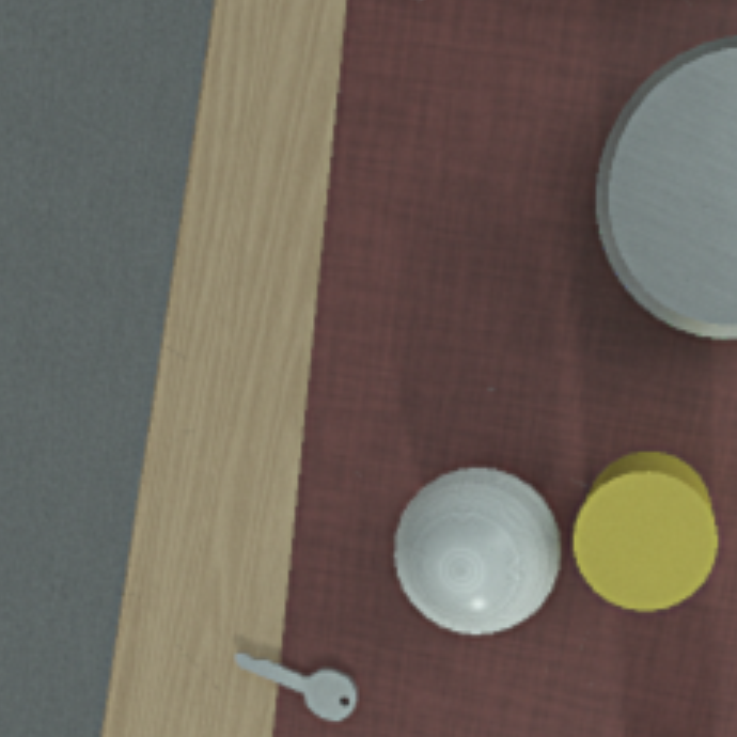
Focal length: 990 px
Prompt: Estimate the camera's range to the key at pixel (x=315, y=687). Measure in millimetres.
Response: 378 mm

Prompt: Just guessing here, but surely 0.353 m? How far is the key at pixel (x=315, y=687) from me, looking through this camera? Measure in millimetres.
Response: 378 mm

